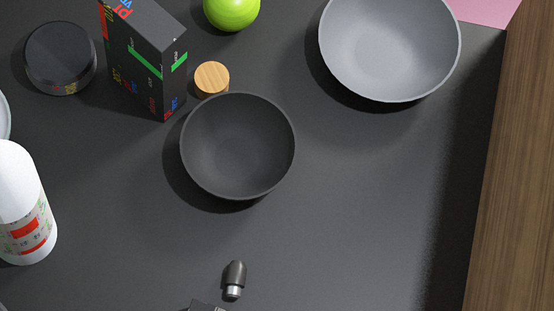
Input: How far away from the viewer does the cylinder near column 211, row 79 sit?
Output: Approximately 1.237 meters.
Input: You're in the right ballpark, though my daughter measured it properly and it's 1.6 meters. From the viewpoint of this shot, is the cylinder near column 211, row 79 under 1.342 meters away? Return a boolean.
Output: False
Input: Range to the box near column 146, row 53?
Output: 1.439 meters from the camera.
